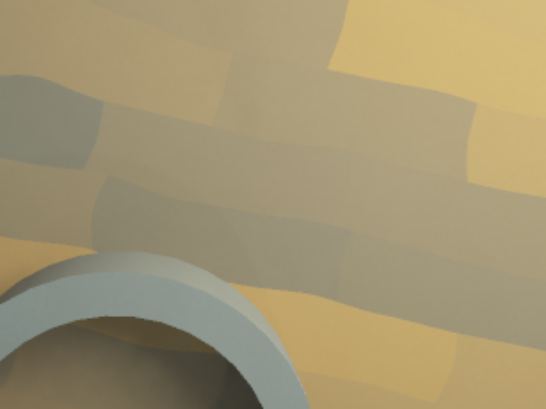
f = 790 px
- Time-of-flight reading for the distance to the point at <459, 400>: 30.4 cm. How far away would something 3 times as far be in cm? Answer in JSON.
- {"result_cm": 91.2}
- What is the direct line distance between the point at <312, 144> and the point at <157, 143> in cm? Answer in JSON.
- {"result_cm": 5.5}
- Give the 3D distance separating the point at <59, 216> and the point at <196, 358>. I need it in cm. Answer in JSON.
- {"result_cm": 7.2}
